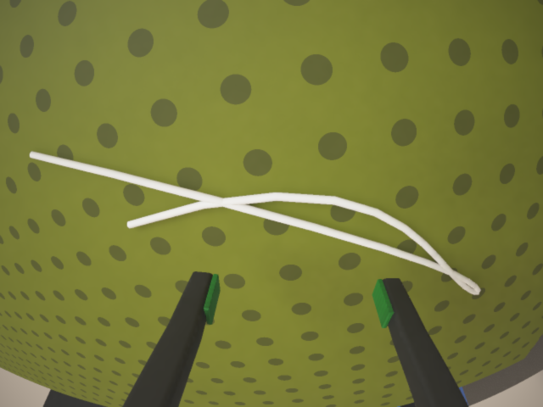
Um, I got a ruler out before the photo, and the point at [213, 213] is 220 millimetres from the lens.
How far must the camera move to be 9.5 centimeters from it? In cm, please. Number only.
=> 12.5
